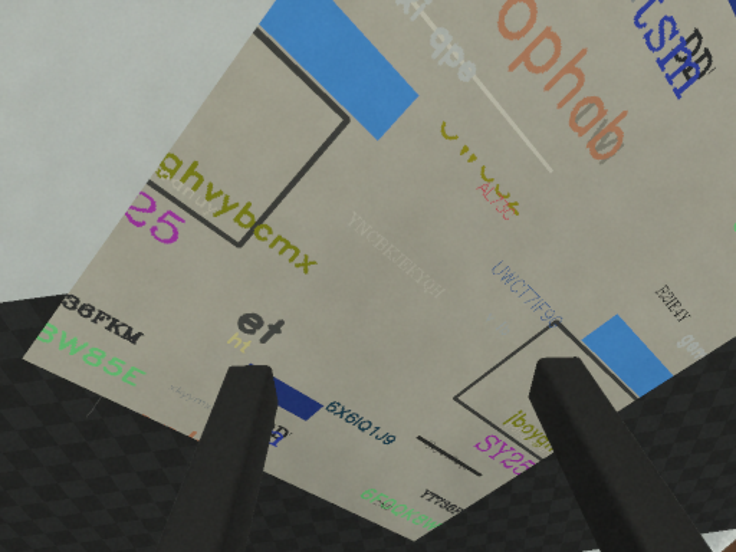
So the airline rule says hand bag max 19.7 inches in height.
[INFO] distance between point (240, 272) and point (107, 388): 3 inches
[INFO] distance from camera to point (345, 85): 4.4 inches
